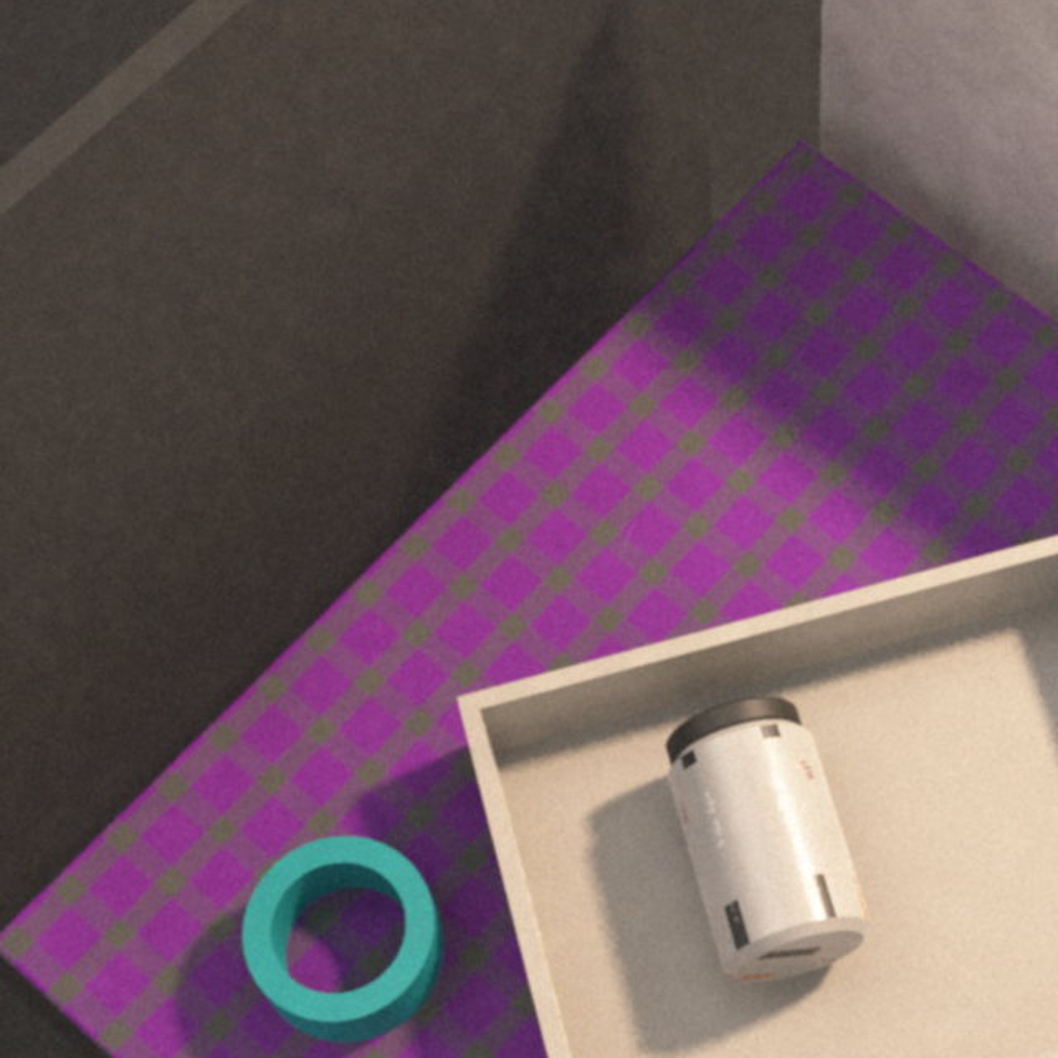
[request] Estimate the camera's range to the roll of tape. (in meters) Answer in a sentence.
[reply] I'd estimate 1.46 m.
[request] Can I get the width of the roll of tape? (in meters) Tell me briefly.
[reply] Around 0.11 m across.
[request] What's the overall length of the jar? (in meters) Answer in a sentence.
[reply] I make the jar about 0.16 m.
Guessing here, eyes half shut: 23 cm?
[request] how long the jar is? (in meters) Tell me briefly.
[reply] Around 0.16 m long.
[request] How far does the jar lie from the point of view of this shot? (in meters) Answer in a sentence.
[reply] Its depth is about 1.41 m.
